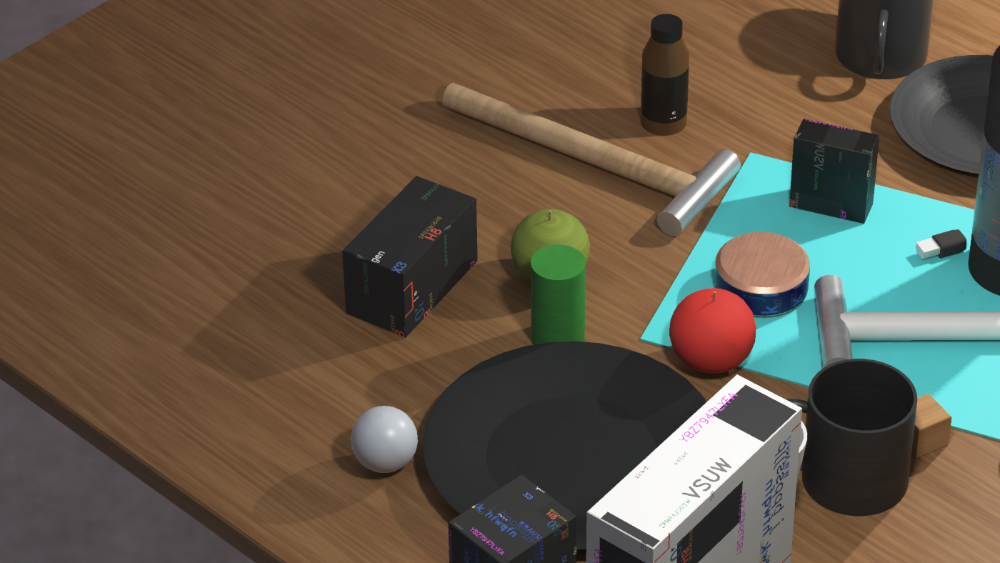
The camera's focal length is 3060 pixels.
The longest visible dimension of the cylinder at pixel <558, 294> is 0.09 metres.
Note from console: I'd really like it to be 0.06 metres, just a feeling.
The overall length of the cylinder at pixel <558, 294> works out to 0.09 metres.
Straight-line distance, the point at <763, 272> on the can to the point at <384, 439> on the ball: 0.4 metres.
